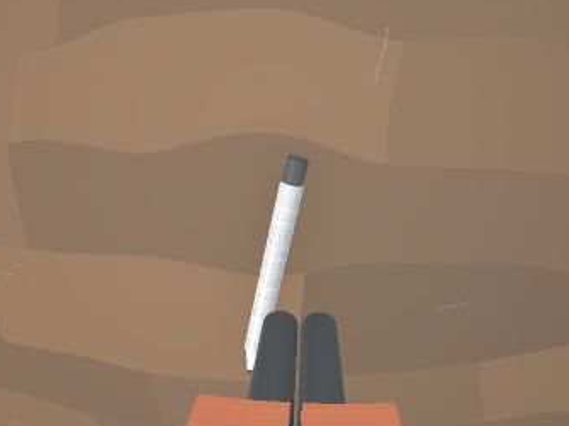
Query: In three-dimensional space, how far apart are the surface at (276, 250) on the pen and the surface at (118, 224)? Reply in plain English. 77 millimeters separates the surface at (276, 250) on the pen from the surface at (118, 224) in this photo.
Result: It comes to 77 millimeters.
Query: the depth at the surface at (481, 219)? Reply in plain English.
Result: It's 165 millimeters away.
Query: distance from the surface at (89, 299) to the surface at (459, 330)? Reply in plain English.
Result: Straight line: 192 millimeters.
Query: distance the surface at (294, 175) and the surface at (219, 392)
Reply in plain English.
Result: It comes to 129 millimeters.
